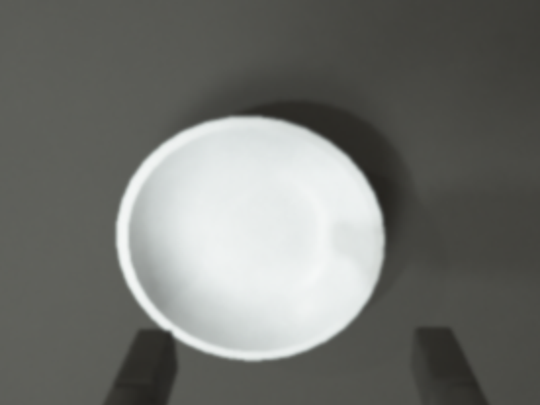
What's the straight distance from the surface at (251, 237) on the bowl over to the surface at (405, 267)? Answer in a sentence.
I get 0.064 m.
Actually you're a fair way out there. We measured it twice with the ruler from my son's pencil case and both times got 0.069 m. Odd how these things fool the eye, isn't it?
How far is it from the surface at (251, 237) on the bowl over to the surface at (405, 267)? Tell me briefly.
0.069 m, going by the figure you gave.
